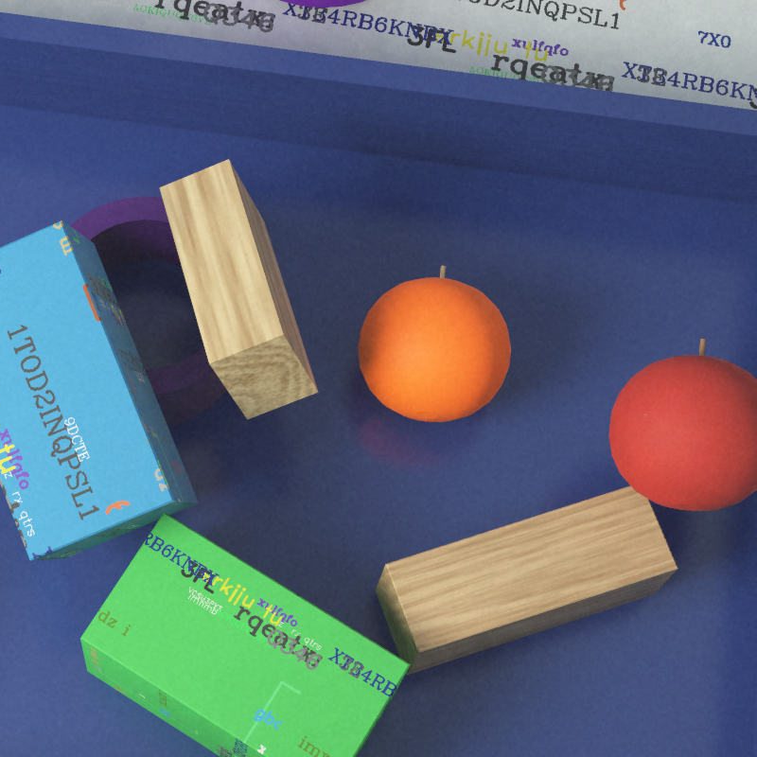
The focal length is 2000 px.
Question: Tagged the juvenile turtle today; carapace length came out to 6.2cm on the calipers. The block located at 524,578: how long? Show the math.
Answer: Depth ≈ 90.2 cm
Opposite edges: (387, 622), (663, 532)
Size in pixels = sqrt((663 - 387)^2 + (622 - 532)^2) = 290 px
True size = depth * size in pixels / focal length = 90.2 * 290 / 2000 = 13.1 cm
